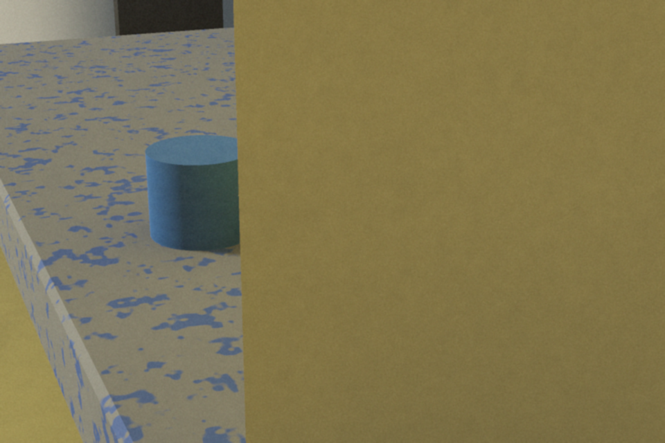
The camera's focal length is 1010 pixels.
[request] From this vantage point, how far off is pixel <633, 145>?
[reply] ~151 millimetres
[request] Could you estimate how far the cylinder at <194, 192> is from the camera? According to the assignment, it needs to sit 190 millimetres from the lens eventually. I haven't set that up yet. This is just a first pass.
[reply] ~288 millimetres
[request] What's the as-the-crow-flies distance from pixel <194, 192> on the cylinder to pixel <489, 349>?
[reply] ~141 millimetres
